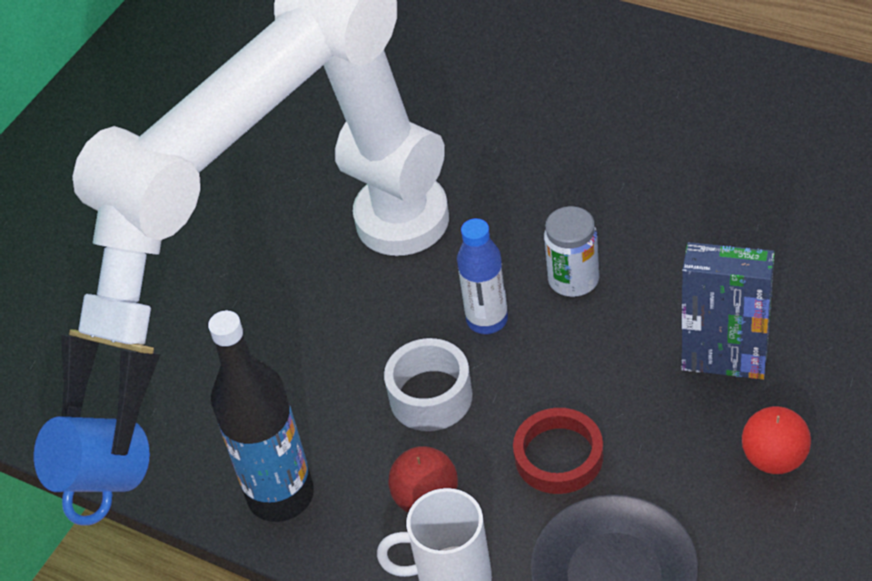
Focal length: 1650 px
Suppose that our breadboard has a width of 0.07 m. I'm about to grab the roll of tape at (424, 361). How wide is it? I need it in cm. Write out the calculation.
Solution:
Depth: about 184.3 cm
Endpoints: (388, 391), (469, 378)
Span in pixels = sqrt((469 - 388)^2 + (391 - 378)^2) = 82 px
Actual span = depth * span in pixels / focal length = 184.3 * 82 / 1650 = 9.2 cm
